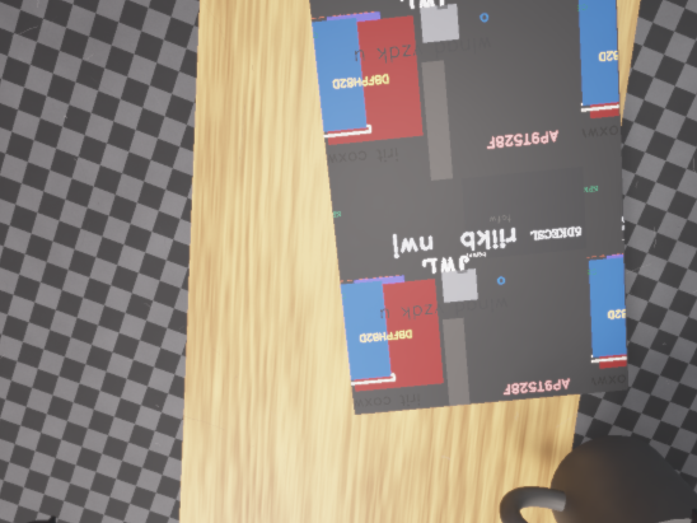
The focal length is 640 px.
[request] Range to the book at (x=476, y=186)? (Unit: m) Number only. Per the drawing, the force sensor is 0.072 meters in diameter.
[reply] 0.299
